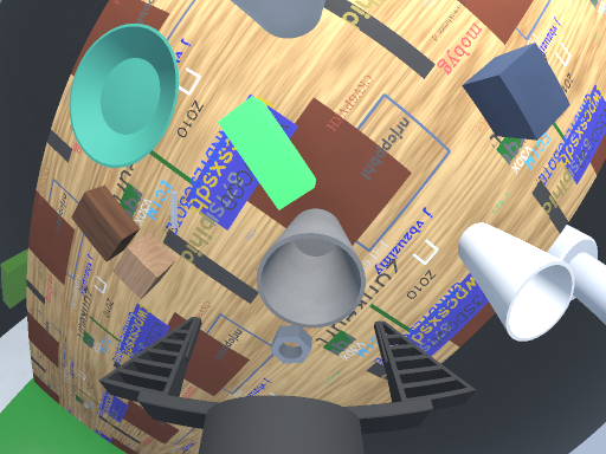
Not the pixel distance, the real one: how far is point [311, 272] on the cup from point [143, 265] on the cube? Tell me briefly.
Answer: Just about 15.7 centimetres.
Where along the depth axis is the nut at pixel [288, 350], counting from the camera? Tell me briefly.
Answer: It's about 30.4 centimetres away.
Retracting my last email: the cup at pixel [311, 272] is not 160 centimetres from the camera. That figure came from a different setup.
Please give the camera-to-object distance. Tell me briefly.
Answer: The cup at pixel [311, 272] sits about 24.4 centimetres away.
